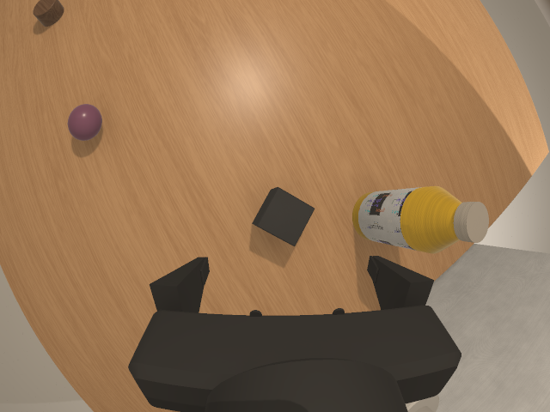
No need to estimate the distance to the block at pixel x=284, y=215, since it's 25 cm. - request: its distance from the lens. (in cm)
25 cm

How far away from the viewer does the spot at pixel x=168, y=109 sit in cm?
26.9 cm

